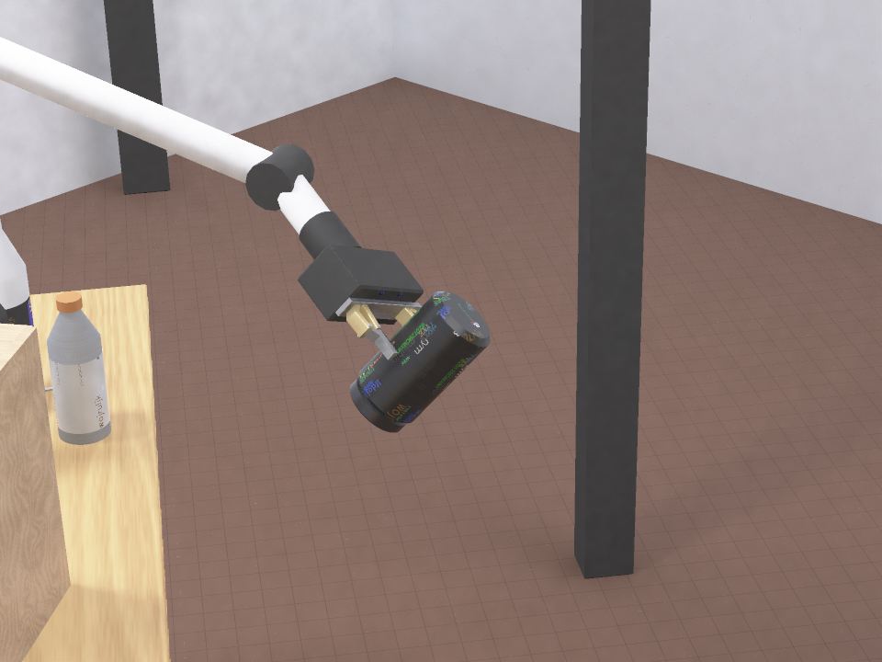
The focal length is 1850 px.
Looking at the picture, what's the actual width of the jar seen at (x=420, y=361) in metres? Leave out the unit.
0.07
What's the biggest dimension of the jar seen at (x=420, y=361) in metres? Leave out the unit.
0.15
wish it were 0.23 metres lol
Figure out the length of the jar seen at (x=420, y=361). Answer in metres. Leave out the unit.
0.15
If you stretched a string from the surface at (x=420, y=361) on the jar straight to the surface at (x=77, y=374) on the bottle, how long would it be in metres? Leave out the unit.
0.52
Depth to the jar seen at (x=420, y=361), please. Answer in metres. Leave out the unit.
1.8
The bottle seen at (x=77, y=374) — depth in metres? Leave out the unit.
2.16
